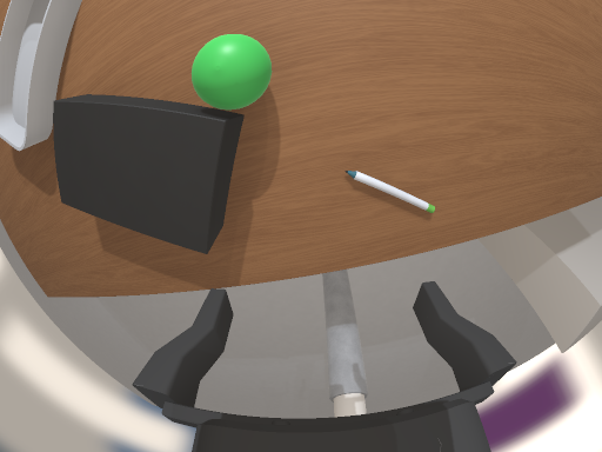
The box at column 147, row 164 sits 15 centimetres from the camera.
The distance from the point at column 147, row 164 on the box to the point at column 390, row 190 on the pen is 20.4 centimetres.
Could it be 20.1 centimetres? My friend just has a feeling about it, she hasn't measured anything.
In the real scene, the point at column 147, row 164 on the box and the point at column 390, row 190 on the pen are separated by 20.4 centimetres, point to point.
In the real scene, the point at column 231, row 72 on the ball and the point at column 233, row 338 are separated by 189.6 centimetres, point to point.
